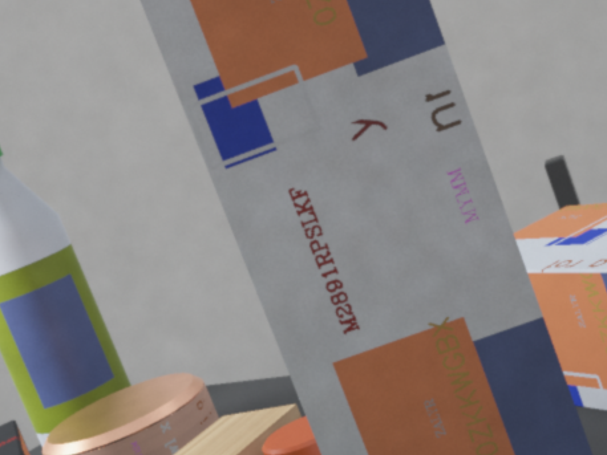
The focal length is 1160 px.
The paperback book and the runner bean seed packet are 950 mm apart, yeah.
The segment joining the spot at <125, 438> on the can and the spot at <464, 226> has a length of 299 mm.
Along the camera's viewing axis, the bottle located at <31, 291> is 664 mm out.
